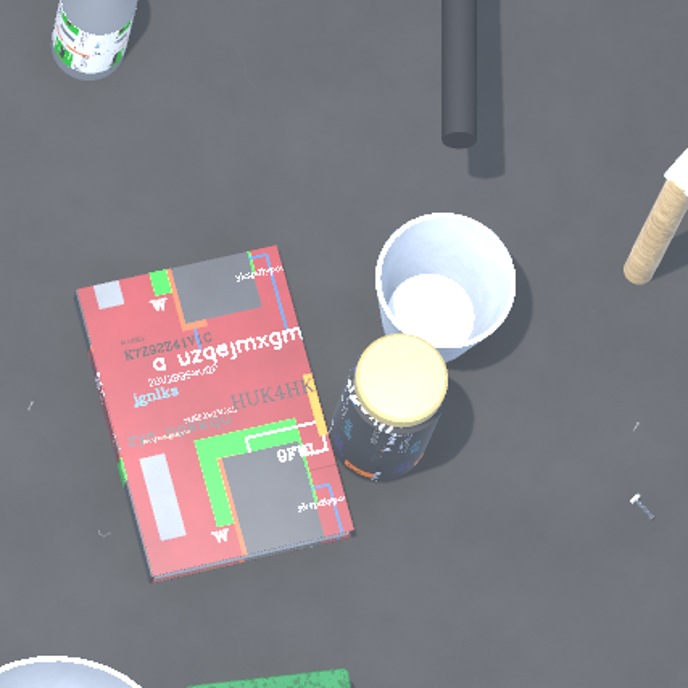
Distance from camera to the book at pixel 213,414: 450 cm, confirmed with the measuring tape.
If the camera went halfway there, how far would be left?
225 cm
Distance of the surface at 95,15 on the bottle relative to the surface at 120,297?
18 cm
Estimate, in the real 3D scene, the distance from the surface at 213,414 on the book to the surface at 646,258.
29 cm
